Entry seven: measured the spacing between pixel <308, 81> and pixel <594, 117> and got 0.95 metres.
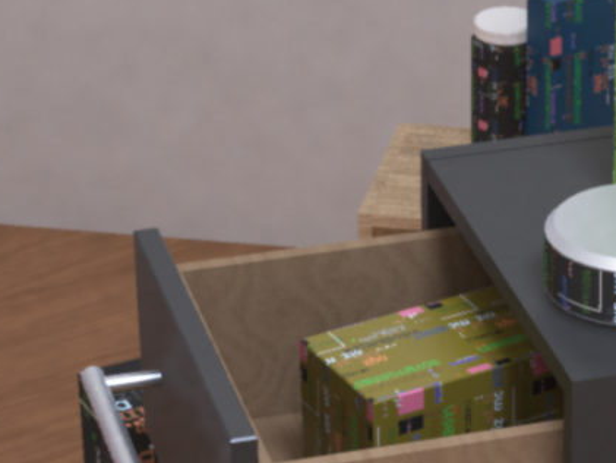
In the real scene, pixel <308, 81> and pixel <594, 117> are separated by 0.95 metres, point to point.
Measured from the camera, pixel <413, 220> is 2.17 metres away.
